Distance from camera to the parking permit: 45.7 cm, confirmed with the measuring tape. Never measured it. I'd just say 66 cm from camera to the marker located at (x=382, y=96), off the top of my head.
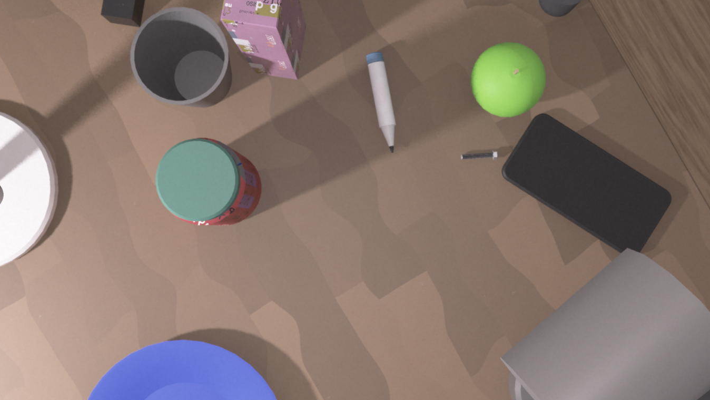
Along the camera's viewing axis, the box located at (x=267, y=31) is 53.8 cm out.
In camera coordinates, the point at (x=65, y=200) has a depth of 70.4 cm.
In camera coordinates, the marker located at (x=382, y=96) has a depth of 69.2 cm.
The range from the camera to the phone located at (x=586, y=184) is 69.5 cm.
